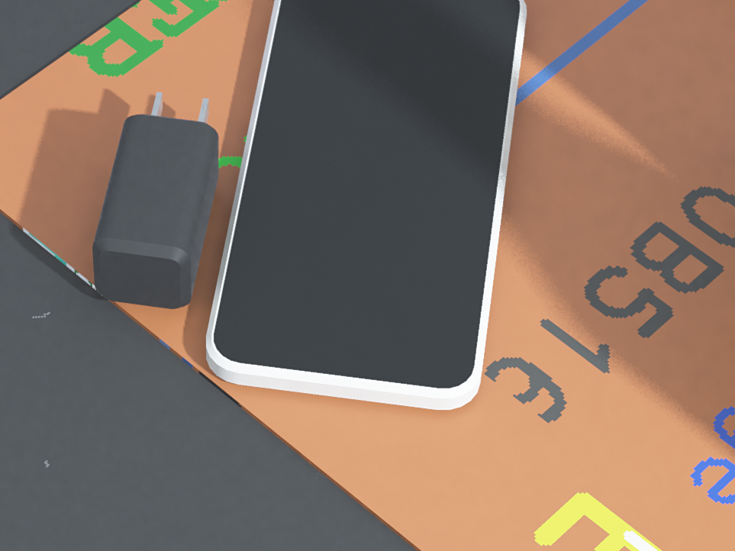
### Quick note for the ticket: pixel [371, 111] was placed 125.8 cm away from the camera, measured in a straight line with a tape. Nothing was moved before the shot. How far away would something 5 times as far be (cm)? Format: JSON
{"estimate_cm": 629}

